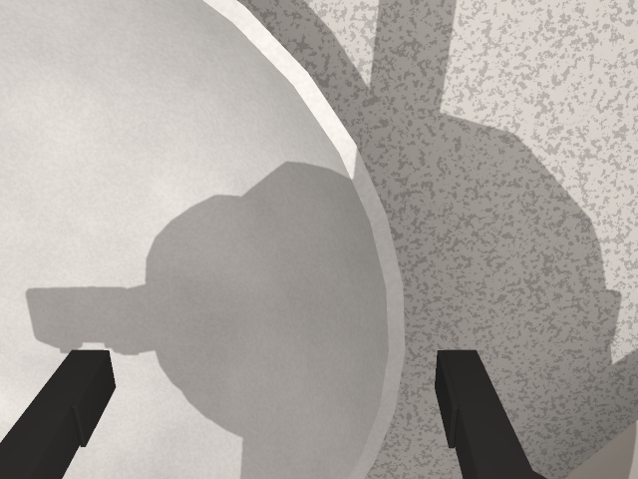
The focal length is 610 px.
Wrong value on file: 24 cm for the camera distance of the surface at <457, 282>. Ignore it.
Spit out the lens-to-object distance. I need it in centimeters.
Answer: 14.4 cm
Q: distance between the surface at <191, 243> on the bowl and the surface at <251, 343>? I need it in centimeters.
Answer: 2.8 cm
